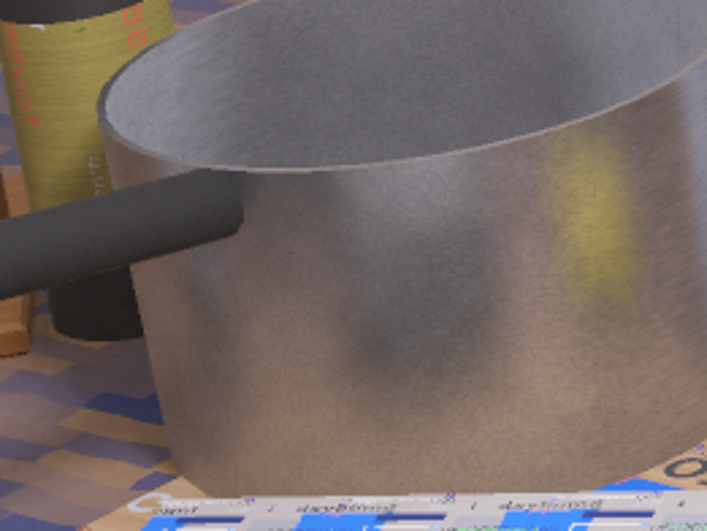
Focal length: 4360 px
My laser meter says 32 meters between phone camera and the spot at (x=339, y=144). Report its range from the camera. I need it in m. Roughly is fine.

That 32 meters doesn't fit this picture. I'd estimate 1.5 meters.

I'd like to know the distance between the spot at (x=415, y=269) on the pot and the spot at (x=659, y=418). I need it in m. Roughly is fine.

roughly 0.1 meters

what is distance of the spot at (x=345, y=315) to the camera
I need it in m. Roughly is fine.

Around 1.3 meters.

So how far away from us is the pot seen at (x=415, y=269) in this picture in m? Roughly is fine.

About 1.3 meters.

